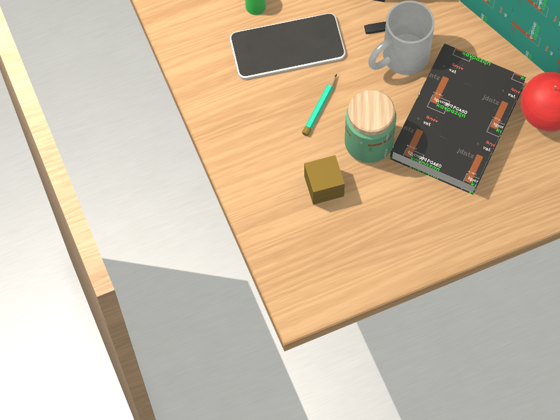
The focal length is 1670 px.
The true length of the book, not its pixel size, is 0.6 feet.
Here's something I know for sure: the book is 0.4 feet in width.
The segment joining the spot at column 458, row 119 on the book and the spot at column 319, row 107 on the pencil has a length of 0.6 feet.
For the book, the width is 0.4 feet.
